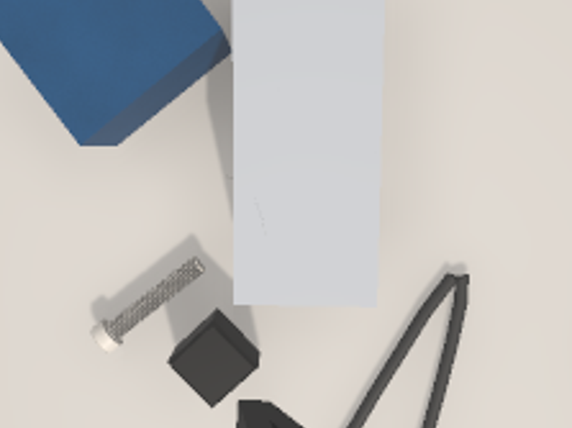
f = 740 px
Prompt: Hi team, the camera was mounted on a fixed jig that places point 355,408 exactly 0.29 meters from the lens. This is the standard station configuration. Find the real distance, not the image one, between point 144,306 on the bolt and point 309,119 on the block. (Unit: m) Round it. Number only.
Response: 0.1

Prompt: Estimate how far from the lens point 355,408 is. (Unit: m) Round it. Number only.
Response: 0.29

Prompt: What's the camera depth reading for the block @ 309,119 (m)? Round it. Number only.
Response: 0.22

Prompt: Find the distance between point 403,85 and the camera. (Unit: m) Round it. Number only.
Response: 0.28

